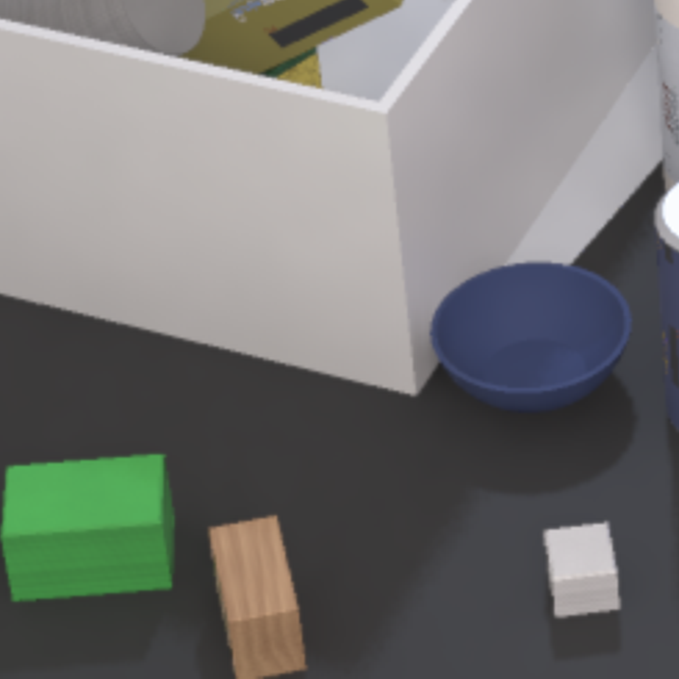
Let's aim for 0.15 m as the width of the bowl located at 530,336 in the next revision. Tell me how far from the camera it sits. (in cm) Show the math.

Real size ≈ 9.4 cm
Opposite edges: (430, 338), (627, 338)
Size in pixels = 627 - 430 = 197 px
Focal length ≈ 4140 px
Depth = focal length × real size / size in pixels = 4140 × 9.4 / 197 = 197.5 cm
